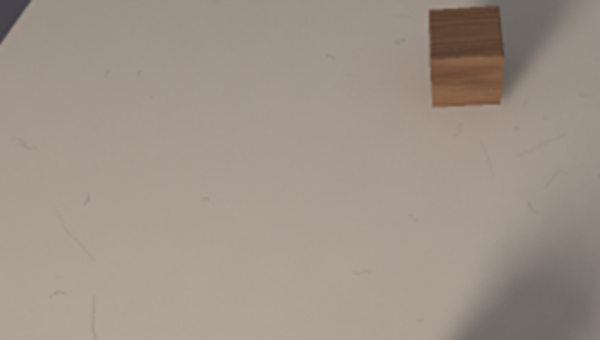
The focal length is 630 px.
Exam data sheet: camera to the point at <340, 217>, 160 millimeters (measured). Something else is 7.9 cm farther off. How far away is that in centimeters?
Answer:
It works out to 23.9 cm.
